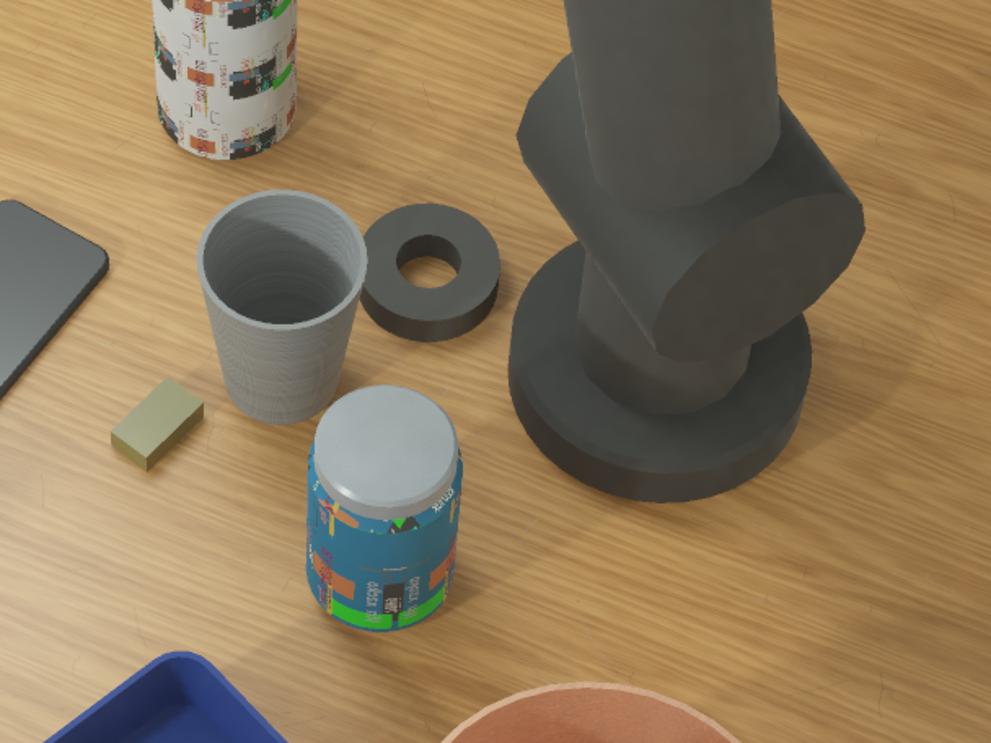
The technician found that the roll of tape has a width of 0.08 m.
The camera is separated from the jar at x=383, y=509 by 1.92 m.
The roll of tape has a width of 0.08 m.
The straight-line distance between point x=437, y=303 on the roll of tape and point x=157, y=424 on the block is 0.19 m.
